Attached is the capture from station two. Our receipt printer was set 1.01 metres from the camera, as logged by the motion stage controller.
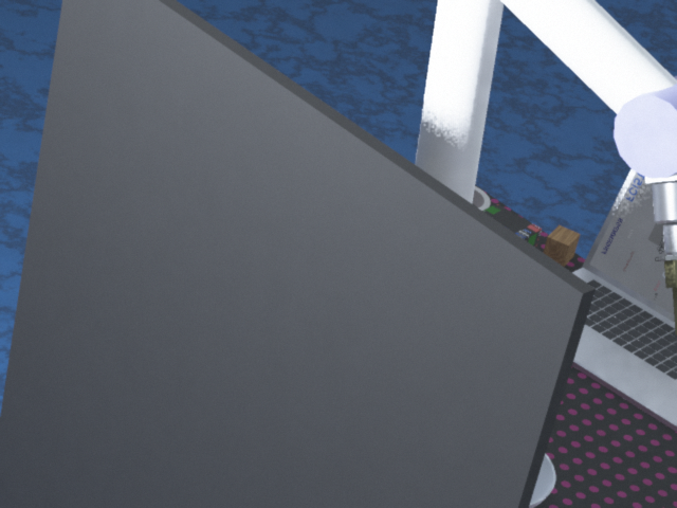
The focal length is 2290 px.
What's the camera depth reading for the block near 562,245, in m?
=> 3.4
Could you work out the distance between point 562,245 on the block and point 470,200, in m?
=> 0.44
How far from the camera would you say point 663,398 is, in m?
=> 3.15
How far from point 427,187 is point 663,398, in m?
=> 0.87
